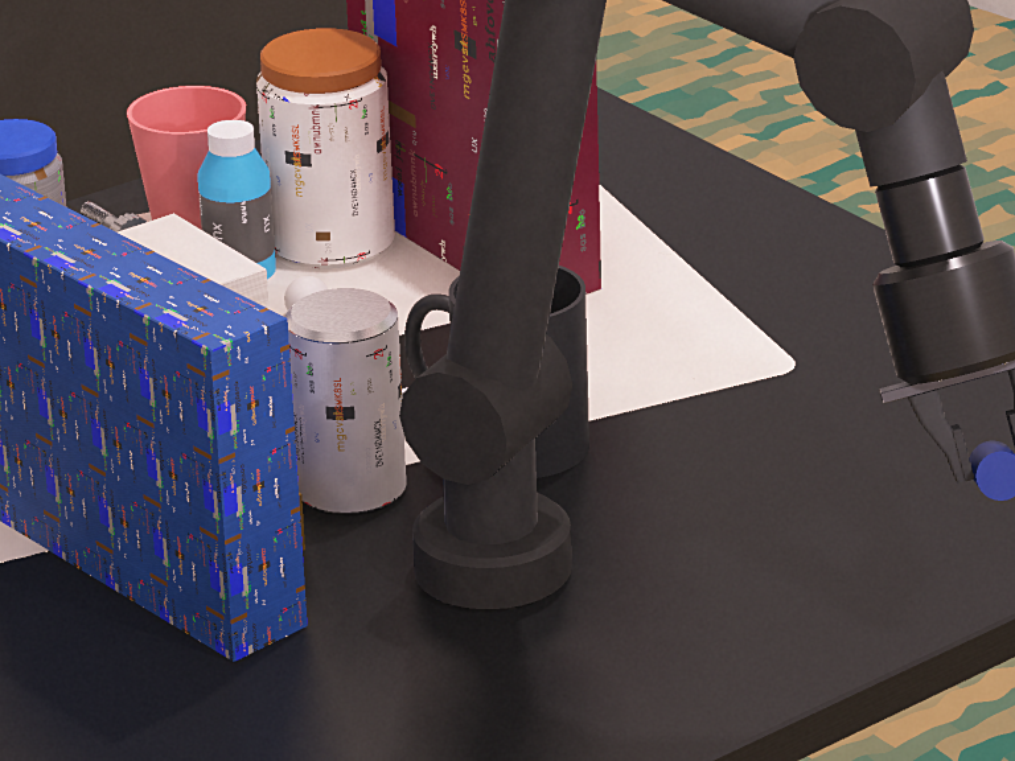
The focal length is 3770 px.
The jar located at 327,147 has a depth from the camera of 2.48m.
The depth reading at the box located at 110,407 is 2.09m.
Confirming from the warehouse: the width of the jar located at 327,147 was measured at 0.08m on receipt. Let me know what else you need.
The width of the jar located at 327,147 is 0.08m.
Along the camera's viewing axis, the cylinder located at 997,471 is 1.87m out.
